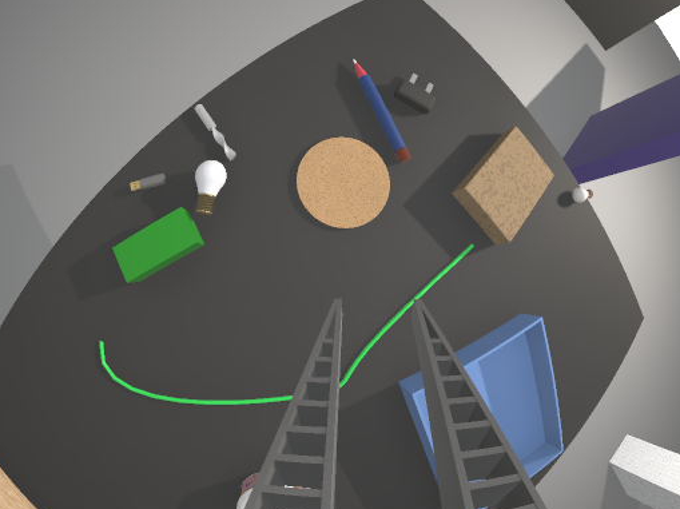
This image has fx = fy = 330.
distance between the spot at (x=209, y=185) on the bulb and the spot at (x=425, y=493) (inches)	17
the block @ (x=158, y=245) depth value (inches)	11
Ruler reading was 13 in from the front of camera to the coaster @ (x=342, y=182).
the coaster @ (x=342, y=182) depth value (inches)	13
